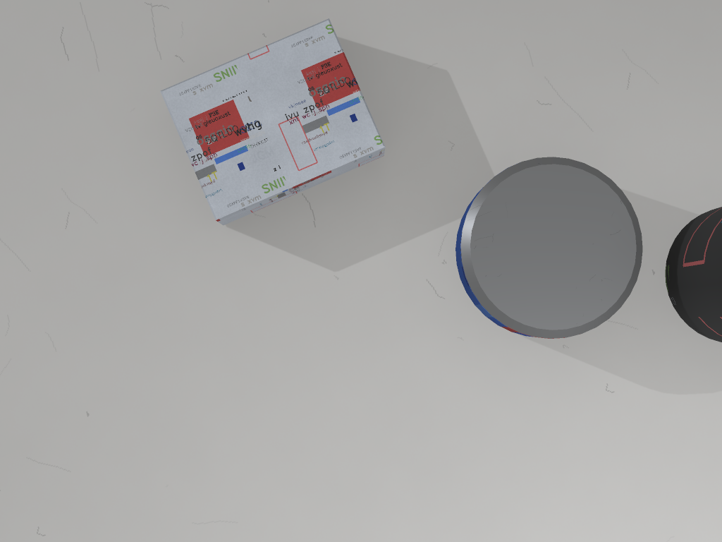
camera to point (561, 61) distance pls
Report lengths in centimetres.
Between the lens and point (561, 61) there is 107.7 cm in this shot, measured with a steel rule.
107.7 cm
